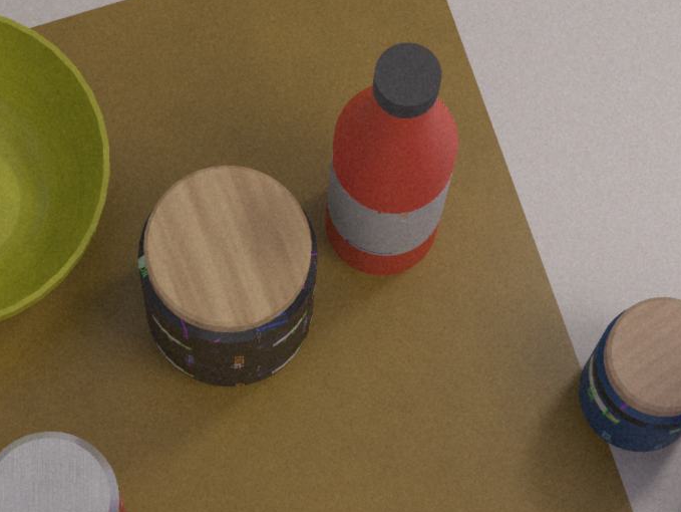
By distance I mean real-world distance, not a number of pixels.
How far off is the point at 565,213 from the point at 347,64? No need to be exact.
Around 0.14 meters, point to point.
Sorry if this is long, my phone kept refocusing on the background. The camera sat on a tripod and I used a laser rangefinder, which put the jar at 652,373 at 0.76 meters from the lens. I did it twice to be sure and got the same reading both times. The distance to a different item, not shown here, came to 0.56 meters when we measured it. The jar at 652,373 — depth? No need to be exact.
No need to estimate: it's 0.76 meters.
